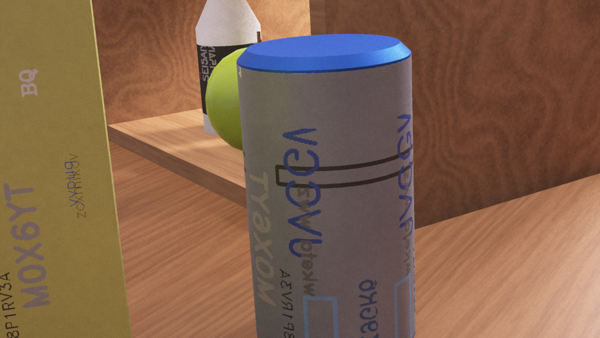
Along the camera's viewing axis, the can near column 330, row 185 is 302 mm out.
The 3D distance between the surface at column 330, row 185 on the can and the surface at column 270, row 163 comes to 24 mm.
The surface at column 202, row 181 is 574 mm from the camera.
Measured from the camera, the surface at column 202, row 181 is 574 mm away.
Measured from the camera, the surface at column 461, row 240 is 456 mm away.
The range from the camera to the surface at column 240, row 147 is 581 mm.
